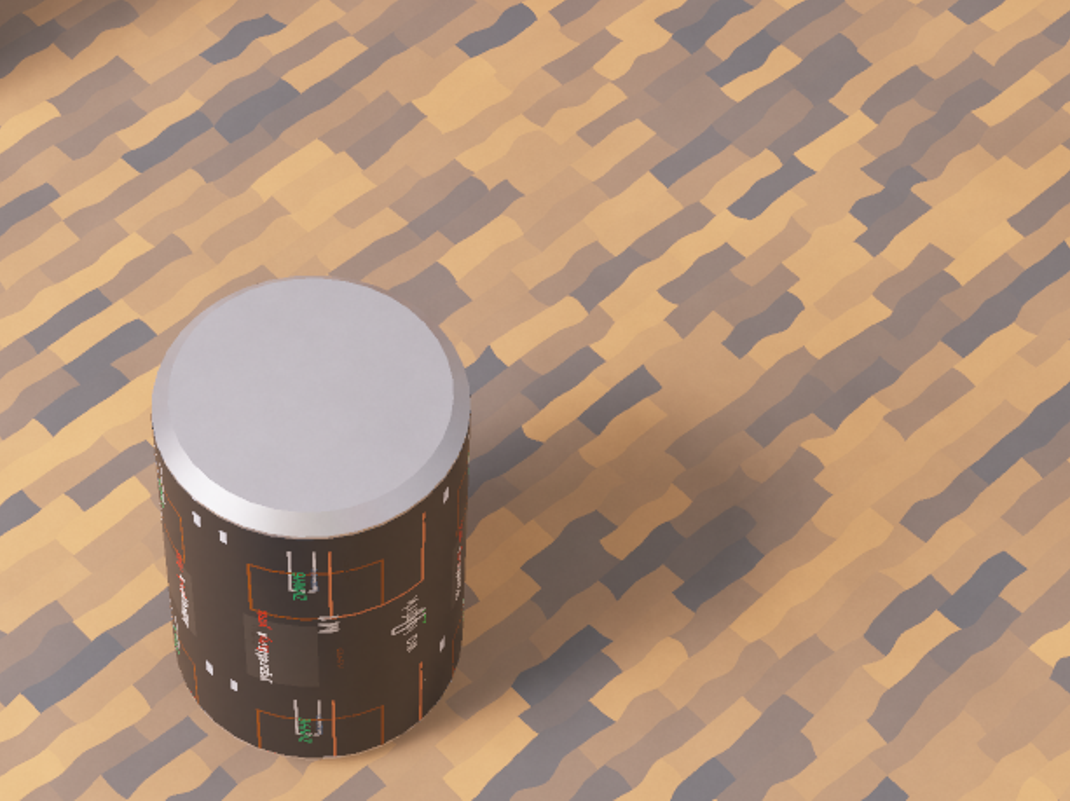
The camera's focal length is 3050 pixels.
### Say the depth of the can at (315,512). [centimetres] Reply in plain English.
The camera is separated from the can at (315,512) by 68.3 cm.

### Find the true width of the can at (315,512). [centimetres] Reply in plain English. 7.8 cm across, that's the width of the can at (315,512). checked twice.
The true width of the can at (315,512) is 7.8 cm.

